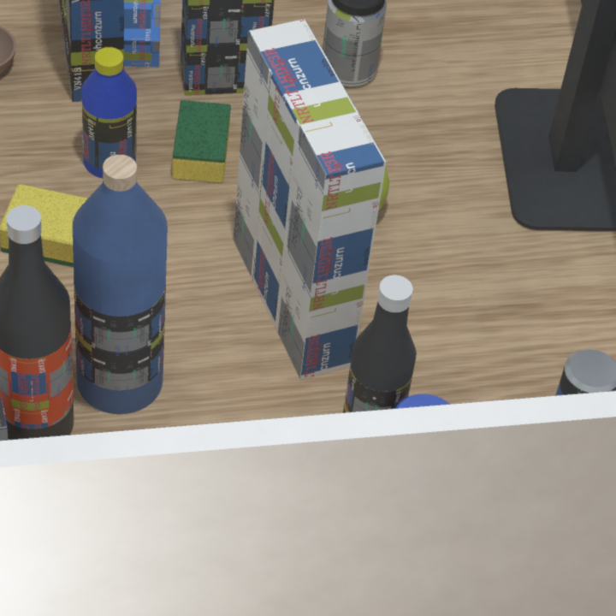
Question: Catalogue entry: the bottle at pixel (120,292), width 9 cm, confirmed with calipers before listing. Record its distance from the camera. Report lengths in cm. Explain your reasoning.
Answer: True span = 9.0 cm (your figure)
Opposite edges: (74, 284), (165, 284)
Span in pixels = 165 - 74 = 91 px
Focal length ≈ 1830 px
Distance = focal length × true span / span in pixels = 1830 × 9.0 / 91 = 181.0 cm
